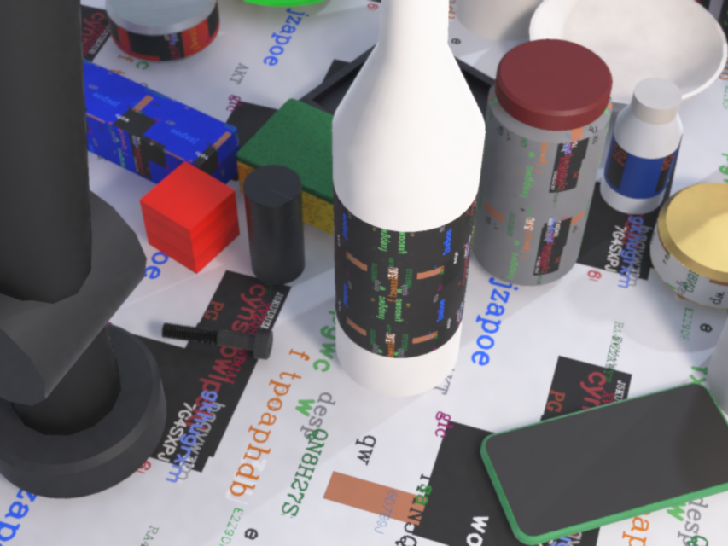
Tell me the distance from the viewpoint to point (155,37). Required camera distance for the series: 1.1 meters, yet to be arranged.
0.866 meters.
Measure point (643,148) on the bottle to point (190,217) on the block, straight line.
0.291 meters.
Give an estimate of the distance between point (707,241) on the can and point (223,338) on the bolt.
0.308 meters.
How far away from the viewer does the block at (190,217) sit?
0.732 meters.
